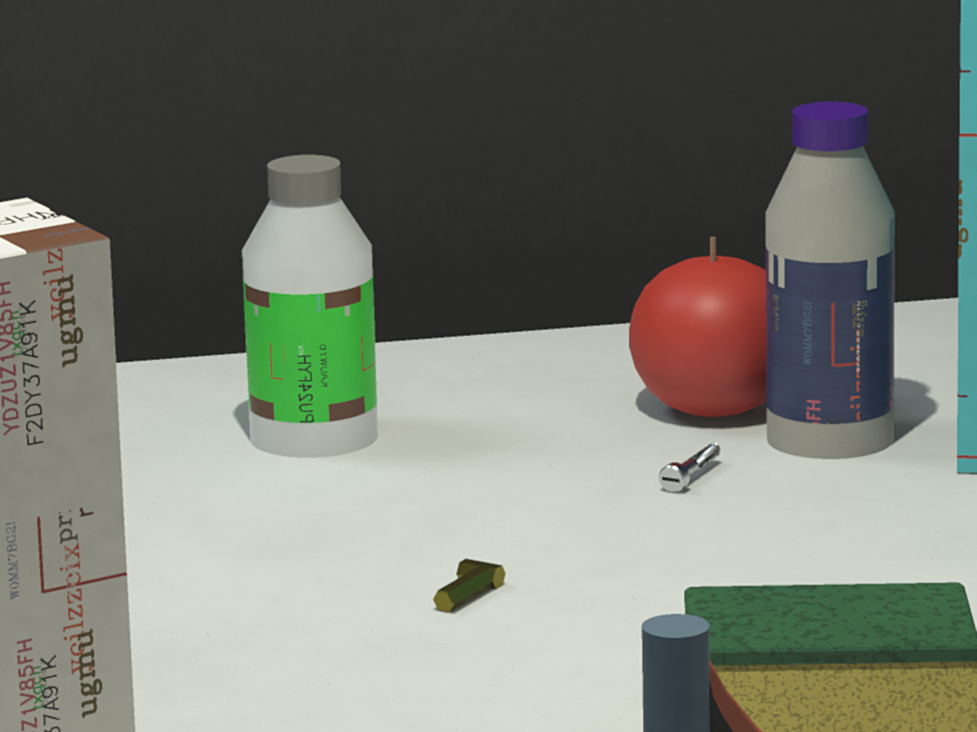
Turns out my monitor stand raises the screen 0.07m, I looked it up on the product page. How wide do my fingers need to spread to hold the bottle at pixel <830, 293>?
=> Maybe 0.05m.
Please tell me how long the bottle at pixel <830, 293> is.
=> 0.14m end to end.
